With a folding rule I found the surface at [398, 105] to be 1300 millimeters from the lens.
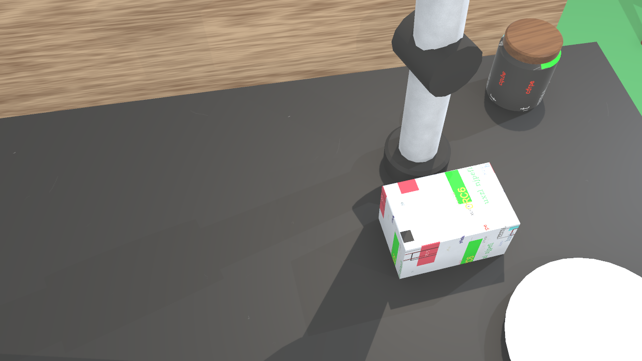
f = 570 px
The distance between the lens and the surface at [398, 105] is 1300 millimeters.
